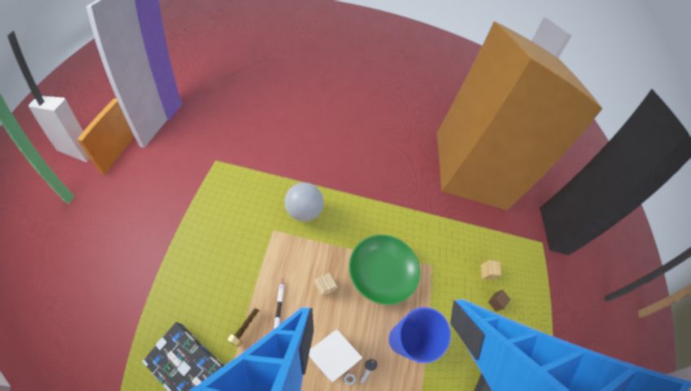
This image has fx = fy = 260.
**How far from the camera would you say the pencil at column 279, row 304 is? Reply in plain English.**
Depth: 36.4cm.

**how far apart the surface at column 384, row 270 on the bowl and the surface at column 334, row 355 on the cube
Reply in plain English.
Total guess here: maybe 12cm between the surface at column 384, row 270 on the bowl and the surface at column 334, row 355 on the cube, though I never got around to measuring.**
Close to 17.4cm.

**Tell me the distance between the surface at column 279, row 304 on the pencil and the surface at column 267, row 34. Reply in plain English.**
Roughly 274.1cm in a straight line.

